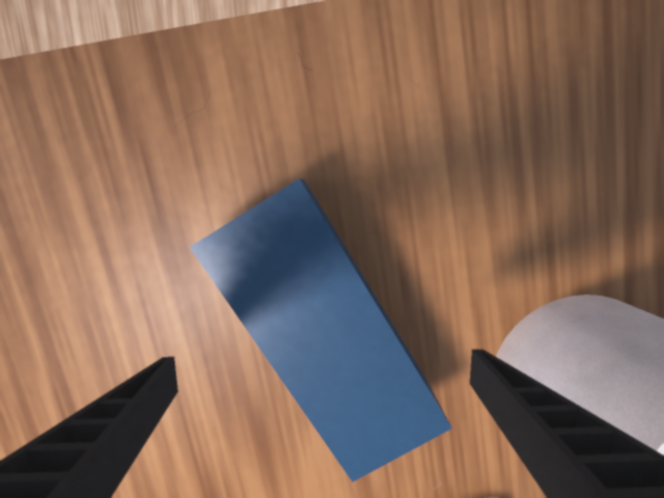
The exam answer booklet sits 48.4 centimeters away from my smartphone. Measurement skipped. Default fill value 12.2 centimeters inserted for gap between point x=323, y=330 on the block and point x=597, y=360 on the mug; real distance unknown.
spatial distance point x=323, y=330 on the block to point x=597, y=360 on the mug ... 9.5 centimeters
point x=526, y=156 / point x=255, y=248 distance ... 11.9 centimeters
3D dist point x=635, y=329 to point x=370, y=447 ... 10.6 centimeters
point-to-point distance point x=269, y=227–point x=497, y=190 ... 9.9 centimeters
